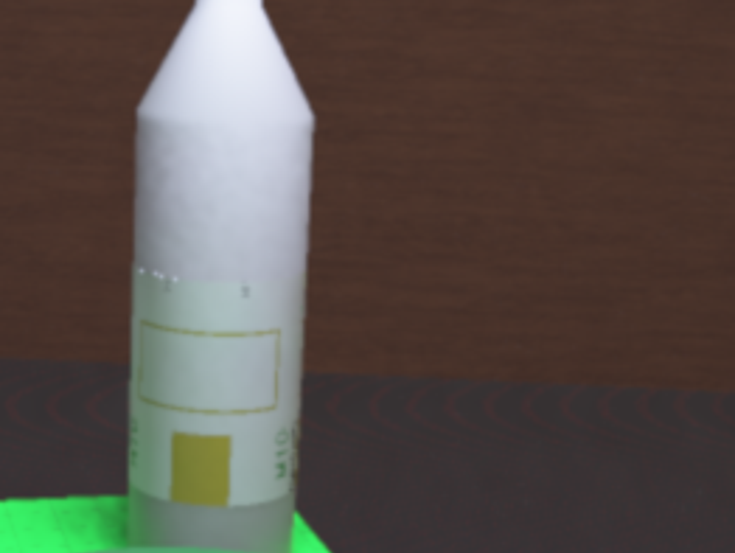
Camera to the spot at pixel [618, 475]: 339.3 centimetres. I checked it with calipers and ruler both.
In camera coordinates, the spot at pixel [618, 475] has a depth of 339.3 centimetres.
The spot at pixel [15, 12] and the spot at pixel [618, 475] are 167.4 centimetres apart.
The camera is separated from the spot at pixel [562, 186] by 395.2 centimetres.
